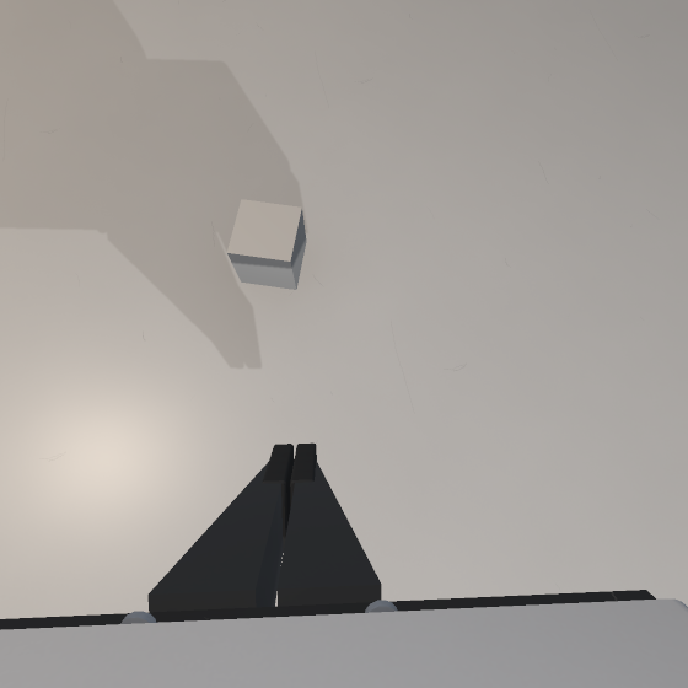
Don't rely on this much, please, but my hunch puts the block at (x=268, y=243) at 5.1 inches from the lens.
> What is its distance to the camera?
~6.9 inches.
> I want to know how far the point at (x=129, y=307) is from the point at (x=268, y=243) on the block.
~3 inches.
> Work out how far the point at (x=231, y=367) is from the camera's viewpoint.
~7.3 inches.
